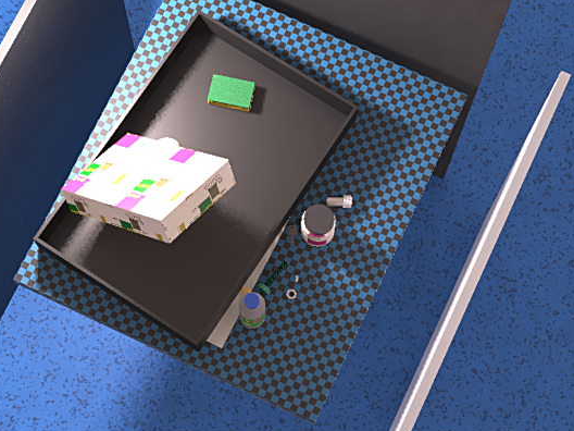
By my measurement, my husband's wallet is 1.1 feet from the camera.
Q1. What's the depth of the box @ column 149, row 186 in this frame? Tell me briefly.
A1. I'd estimate 9.5 feet.

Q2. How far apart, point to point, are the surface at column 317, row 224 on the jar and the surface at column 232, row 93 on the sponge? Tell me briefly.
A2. About 1.2 feet apart.

